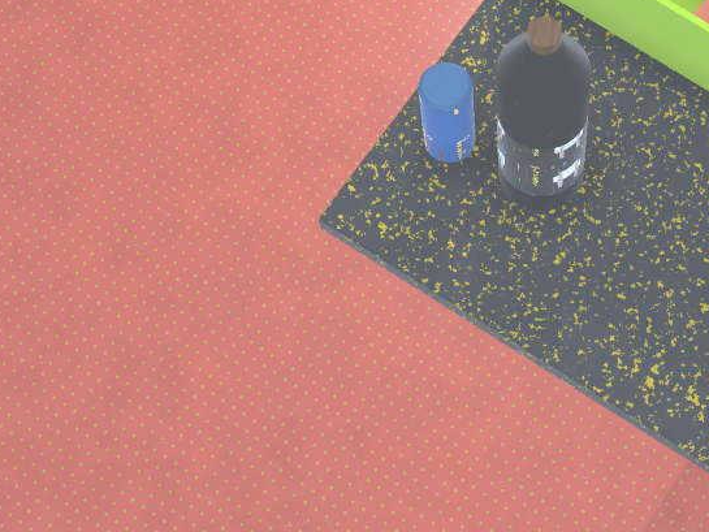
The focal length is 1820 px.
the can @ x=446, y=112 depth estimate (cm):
177
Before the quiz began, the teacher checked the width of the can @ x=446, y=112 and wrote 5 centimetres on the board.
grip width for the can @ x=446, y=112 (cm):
5
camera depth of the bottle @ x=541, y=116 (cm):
167
